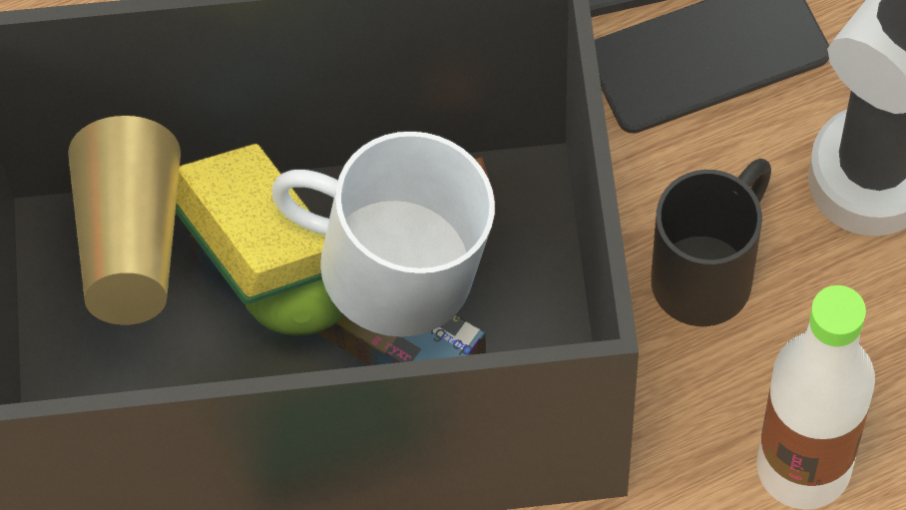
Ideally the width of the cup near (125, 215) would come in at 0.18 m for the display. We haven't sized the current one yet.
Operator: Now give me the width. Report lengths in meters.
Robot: approximately 0.06 m
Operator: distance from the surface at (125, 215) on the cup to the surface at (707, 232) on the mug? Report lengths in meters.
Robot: approximately 0.41 m
